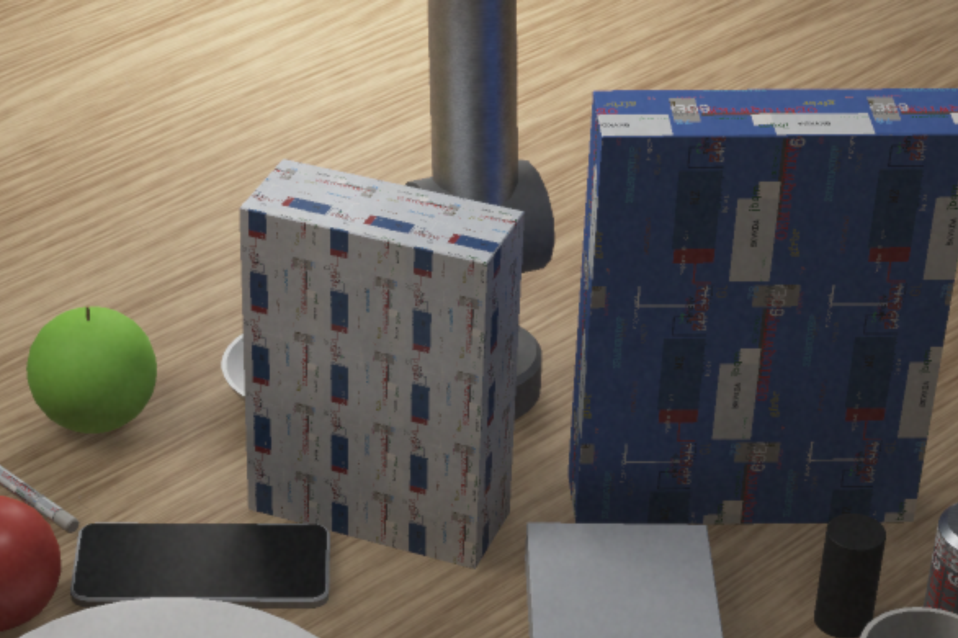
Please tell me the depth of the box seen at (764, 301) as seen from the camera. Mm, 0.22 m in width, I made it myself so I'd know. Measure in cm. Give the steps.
True span: about 22.0 cm, as given
Opposite edges: (581, 293), (946, 317)
Span in pixels = sqrt((946 - 581)^2 + (317 - 293)^2) = 366 px
Focal length: about 2550 px
Depth = focal length * true span / span in pixels = 2550 * 22.0 / 366 = 153.3 cm
